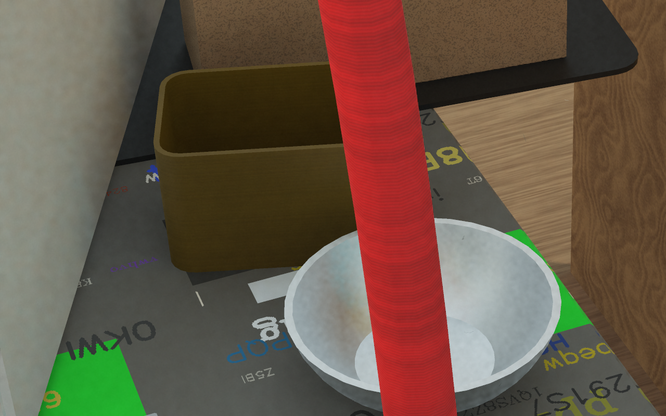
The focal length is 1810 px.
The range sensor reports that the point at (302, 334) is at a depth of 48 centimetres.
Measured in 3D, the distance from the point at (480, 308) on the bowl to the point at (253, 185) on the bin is 7 centimetres.
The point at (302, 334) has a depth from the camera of 48 centimetres.
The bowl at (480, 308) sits 50 centimetres from the camera.
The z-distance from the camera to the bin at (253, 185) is 51 centimetres.
